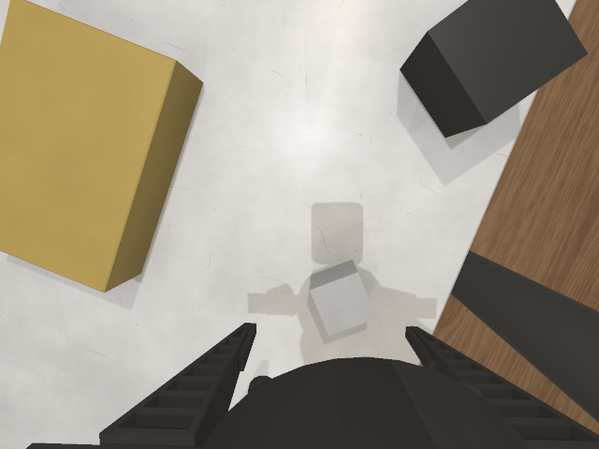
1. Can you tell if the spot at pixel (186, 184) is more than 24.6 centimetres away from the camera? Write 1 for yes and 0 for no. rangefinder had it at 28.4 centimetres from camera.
1
